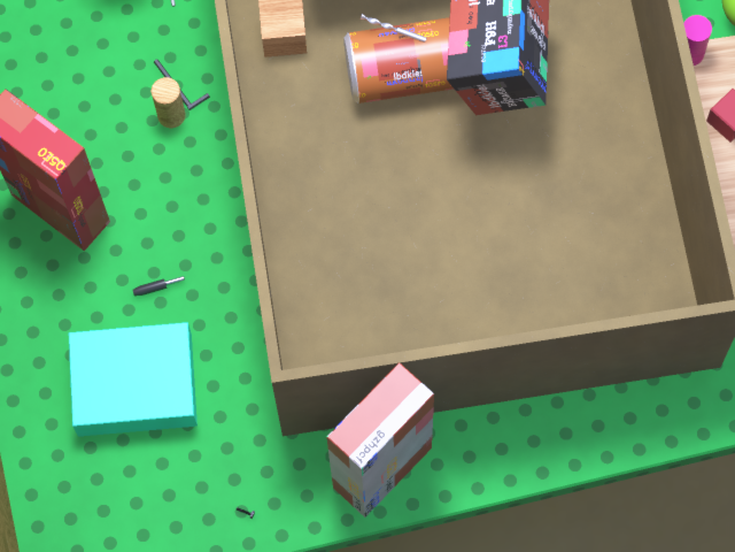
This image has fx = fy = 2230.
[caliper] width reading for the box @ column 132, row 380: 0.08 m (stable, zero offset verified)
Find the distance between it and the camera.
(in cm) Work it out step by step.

Actual size = 8.0 cm (your figure)
Edges: (71, 384), (194, 374)
Size in the image = √((194 - 71)² + (384 - 374)²) = 123 px
Depth = focal length × actual size / size in the image = 2230 × 8.0 / 123 = 145.0 cm
